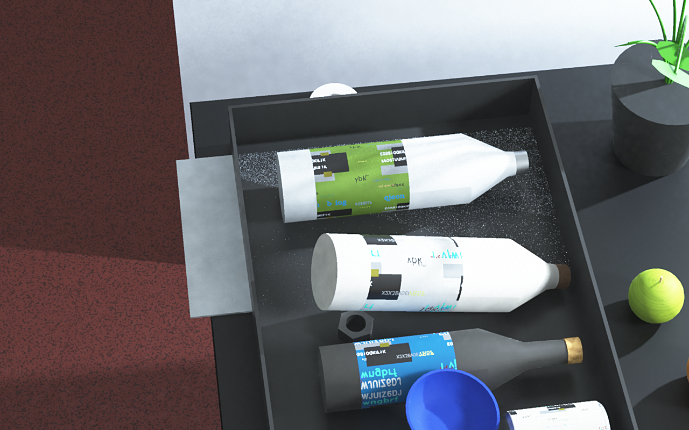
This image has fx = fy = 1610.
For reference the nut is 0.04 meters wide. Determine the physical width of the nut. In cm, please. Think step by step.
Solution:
Real span ≈ 4.0 cm (from the question)
There's nothing to calculate: the width is 4.0 cm.
